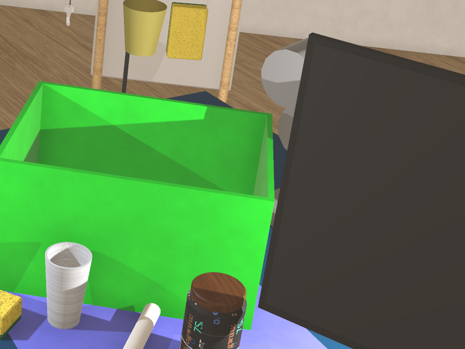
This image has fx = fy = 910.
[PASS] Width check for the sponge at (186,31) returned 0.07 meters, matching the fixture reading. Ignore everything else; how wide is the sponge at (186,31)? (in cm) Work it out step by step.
True size = 7.0 cm (from the question)
Answer: 7.0 cm
